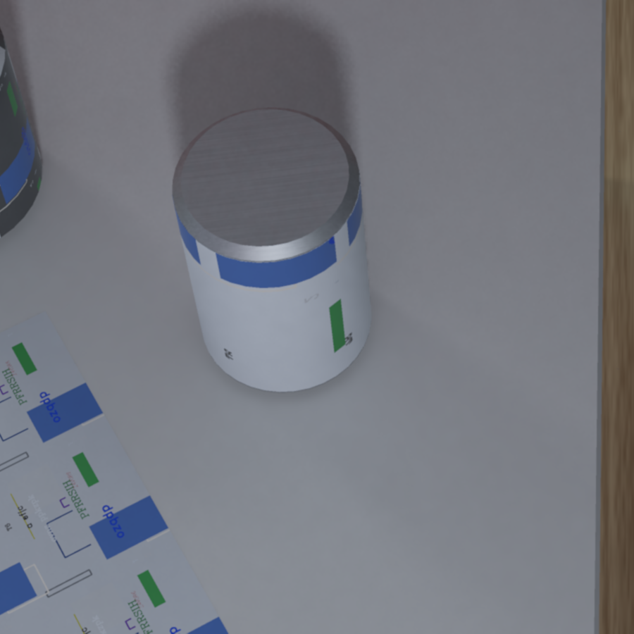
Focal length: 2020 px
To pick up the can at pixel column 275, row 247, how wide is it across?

2.8in

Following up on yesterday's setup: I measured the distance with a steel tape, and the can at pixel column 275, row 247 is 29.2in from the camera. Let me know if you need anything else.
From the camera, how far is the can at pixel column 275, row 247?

29.2in

